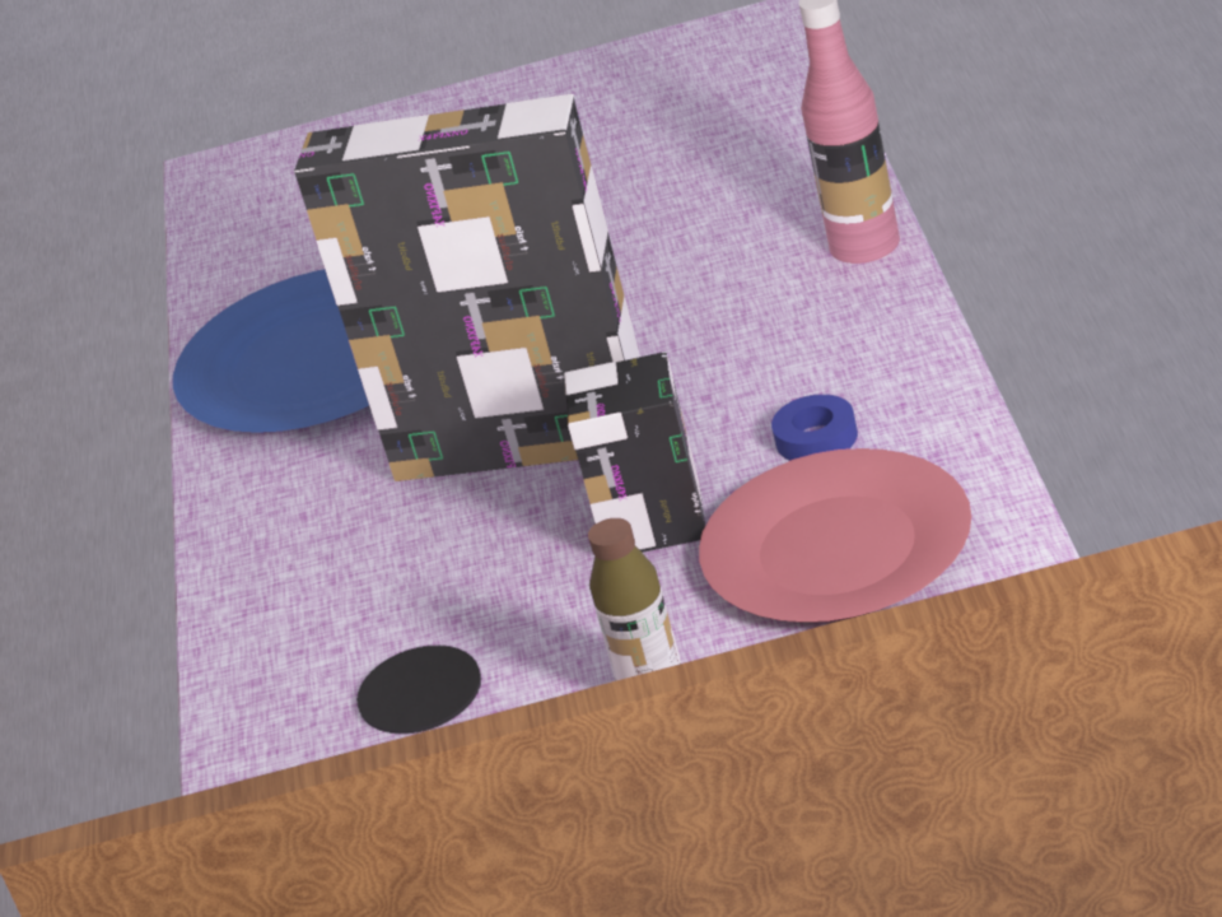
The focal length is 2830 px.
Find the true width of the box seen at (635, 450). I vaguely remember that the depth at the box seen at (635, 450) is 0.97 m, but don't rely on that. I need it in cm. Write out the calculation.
Distance ≈ 204.9 cm
Opposite edges: (580, 469), (688, 443)
Size in the image = √((688 − 580)² + (469 − 443)²) = 111 px
Real size = distance × size in the image ÷ focal length = 204.9 × 111 ÷ 2830 = 8.0 cm
